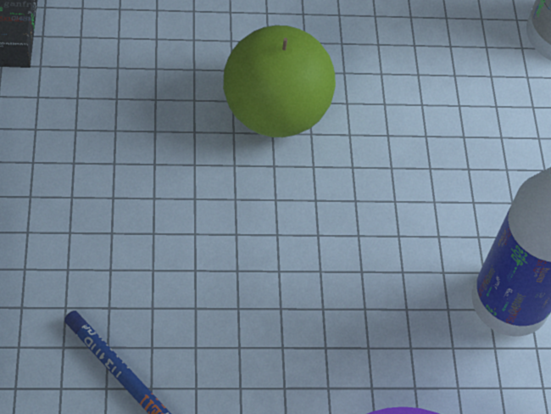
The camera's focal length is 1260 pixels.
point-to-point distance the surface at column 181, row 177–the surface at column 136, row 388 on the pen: 15.8 cm
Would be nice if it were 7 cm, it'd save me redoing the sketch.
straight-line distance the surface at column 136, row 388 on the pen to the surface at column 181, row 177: 15.8 cm
